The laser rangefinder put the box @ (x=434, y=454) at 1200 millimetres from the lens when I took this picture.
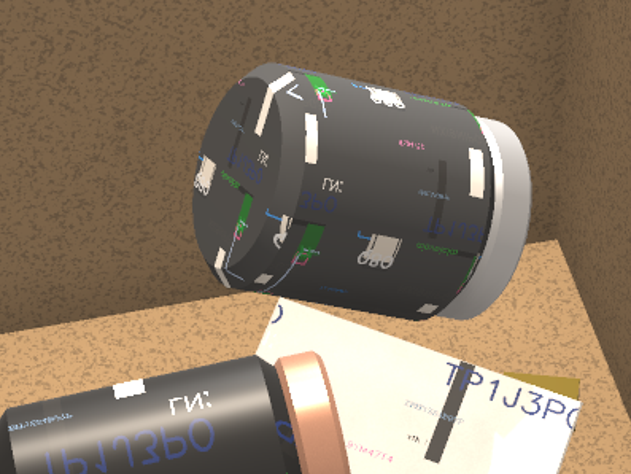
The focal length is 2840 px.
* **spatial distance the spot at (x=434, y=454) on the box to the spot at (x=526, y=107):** 283 millimetres
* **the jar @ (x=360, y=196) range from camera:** 1196 millimetres
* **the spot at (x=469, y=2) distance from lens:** 1374 millimetres
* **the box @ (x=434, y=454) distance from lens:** 1200 millimetres
